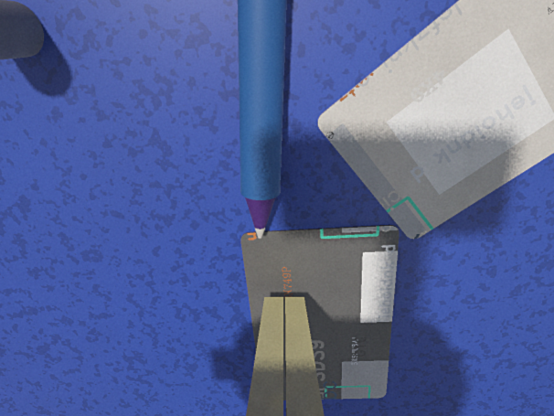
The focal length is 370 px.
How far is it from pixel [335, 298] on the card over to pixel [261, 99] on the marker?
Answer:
roughly 0.079m
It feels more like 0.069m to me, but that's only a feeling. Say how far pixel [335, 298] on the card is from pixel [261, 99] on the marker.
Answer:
The distance is about 0.079m.
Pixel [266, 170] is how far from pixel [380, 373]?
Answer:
roughly 0.105m
